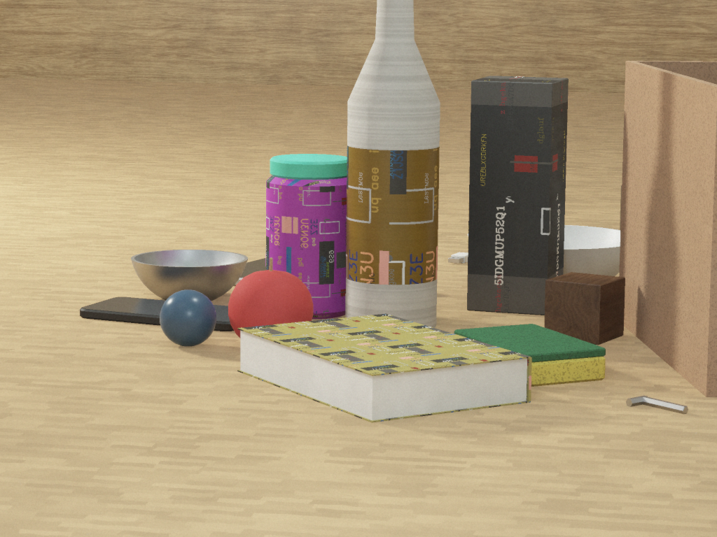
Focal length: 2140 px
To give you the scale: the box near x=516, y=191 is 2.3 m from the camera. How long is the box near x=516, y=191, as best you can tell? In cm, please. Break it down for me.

Distance: about 230.0 cm (as stated)
Endpoints: (513, 312), (520, 77)
Apparent size = sqrt((520 - 513)^2 + (312 - 77)^2) = 235 px
Physical size = distance * apparent size / focal length = 230.0 * 235 / 2140 = 25.3 cm
